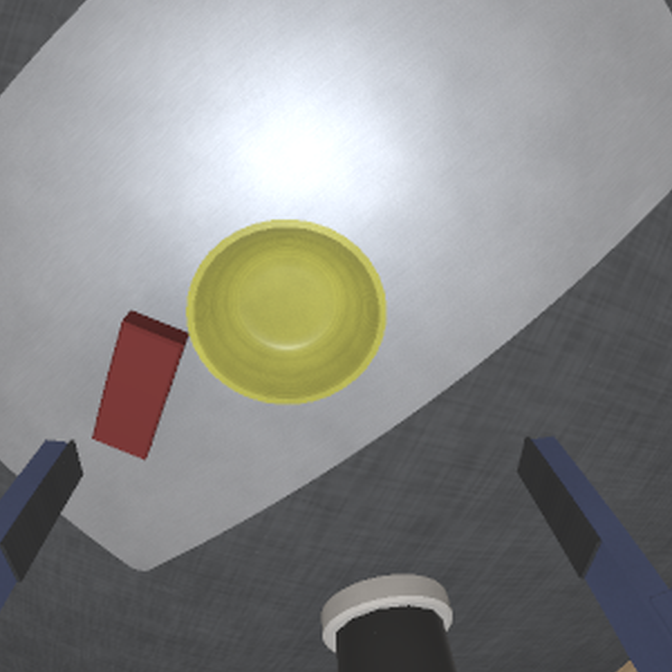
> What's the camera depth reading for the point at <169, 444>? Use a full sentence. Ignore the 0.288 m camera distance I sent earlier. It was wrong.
The camera sees the point at <169, 444> at a depth of 0.244 m.
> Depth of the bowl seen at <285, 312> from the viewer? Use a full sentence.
Seen from the camera, the bowl seen at <285, 312> lies at a depth of 0.213 m.
